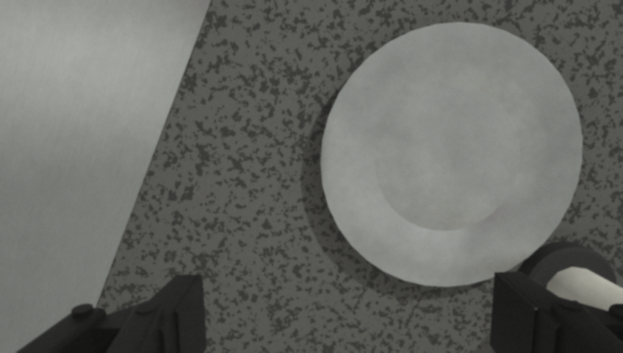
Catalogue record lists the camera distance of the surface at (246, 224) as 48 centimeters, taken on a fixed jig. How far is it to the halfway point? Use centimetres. Going by the figure you gave, it's 24 centimeters.
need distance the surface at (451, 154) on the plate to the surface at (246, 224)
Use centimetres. From the surface at (451, 154) on the plate to the surface at (246, 224) it is 25 centimeters.
